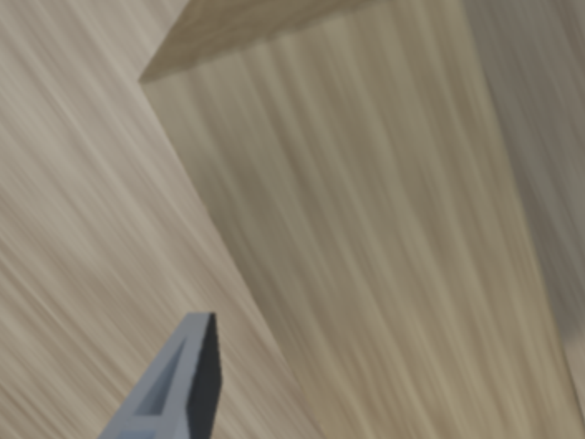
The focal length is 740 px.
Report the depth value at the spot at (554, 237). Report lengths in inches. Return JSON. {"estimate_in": 7.1}
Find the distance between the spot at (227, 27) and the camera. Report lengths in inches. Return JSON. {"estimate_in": 4.2}
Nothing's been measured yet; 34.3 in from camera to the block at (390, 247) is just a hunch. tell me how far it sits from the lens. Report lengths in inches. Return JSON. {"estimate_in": 4.4}
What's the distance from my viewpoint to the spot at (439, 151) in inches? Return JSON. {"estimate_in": 4}
